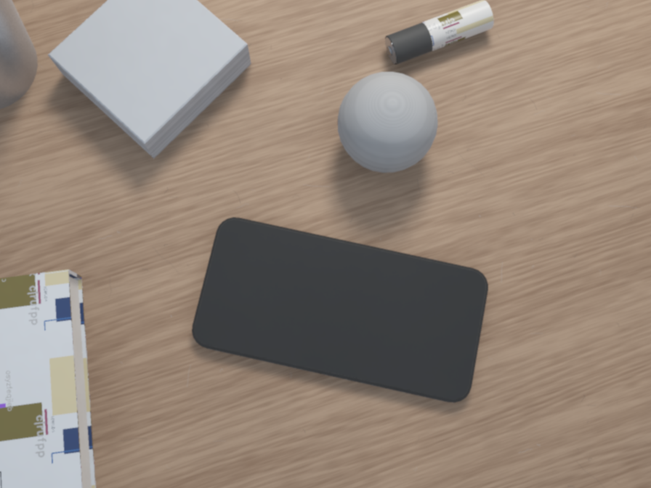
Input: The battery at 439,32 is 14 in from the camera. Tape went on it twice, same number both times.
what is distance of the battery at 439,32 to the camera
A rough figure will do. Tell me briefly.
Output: 14 in from the camera.
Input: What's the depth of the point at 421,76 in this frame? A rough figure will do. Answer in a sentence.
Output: The depth is 14 in.
